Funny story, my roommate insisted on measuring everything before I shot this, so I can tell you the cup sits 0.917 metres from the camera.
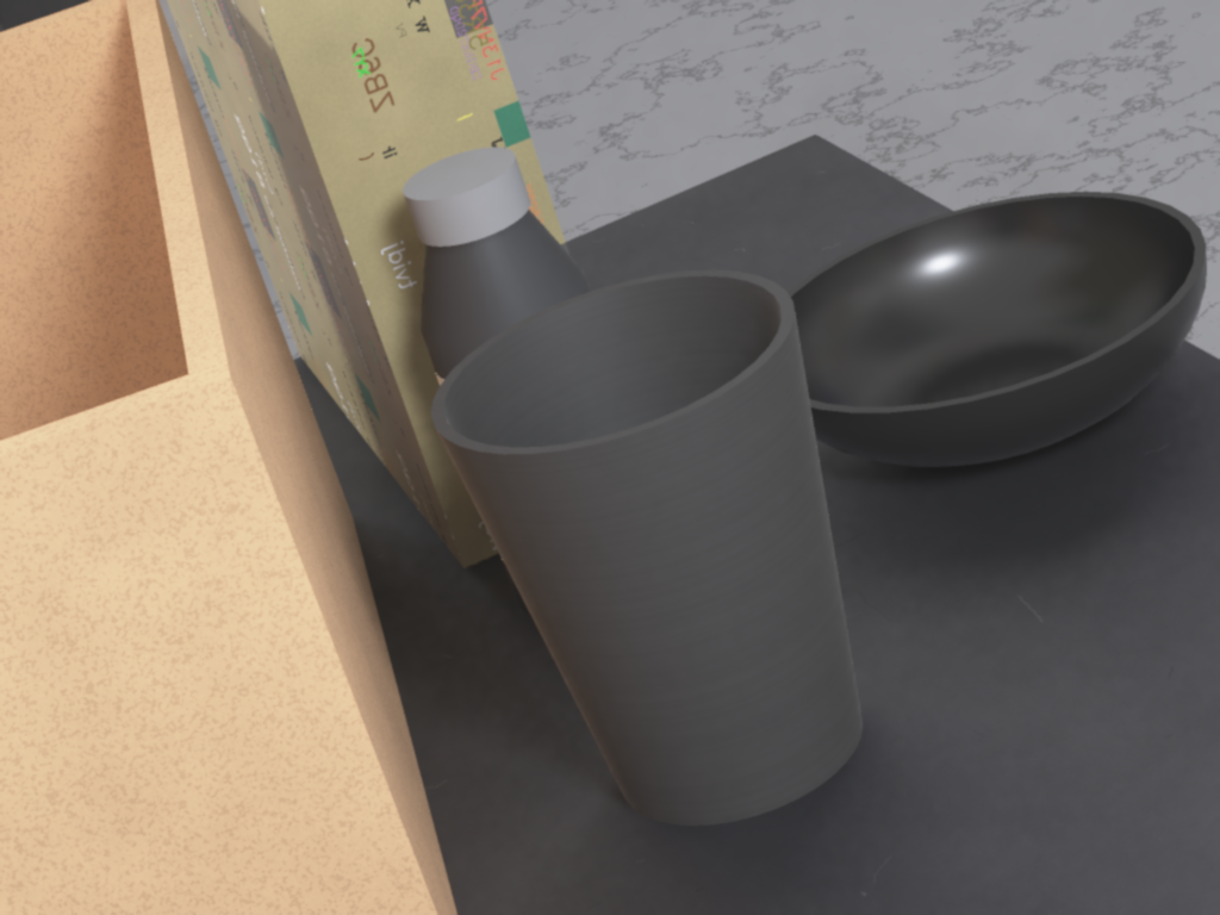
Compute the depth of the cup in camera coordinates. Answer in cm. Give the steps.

Depth: about 91.7 cm (as stated)
So the depth is 91.7 cm.
